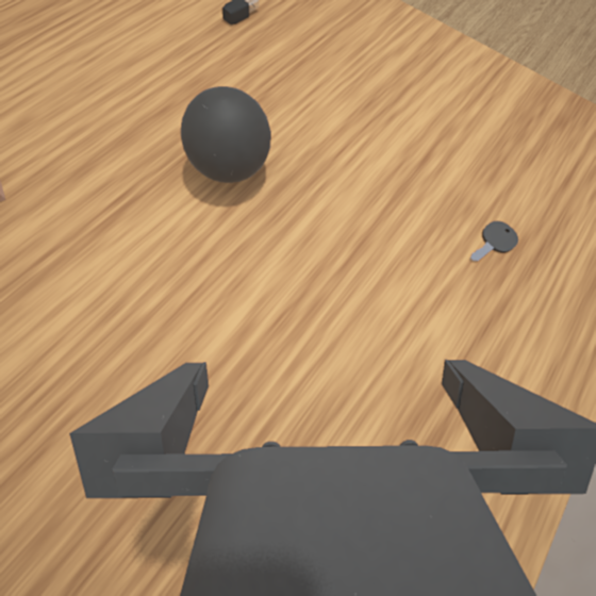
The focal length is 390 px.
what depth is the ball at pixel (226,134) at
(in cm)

26.2 centimetres

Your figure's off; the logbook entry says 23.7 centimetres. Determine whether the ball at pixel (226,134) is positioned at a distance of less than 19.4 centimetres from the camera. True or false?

false

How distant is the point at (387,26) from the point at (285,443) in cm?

39.2 centimetres

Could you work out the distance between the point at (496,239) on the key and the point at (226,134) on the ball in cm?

20.2 centimetres

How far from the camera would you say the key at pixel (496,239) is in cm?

28.5 centimetres

